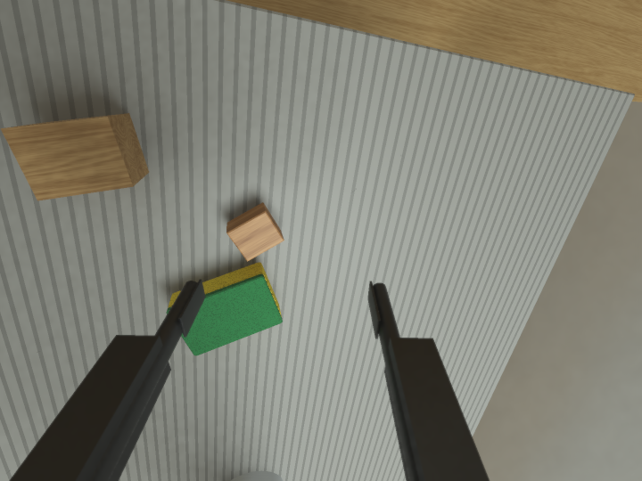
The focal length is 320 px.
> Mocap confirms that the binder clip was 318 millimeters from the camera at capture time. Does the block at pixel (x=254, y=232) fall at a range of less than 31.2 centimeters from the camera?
yes
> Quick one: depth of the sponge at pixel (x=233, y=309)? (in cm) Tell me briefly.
Relative to the camera, the sponge at pixel (x=233, y=309) sits at a depth of 27.6 centimeters.
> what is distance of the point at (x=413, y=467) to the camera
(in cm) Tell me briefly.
The point at (x=413, y=467) has a depth from the camera of 9.7 centimeters.
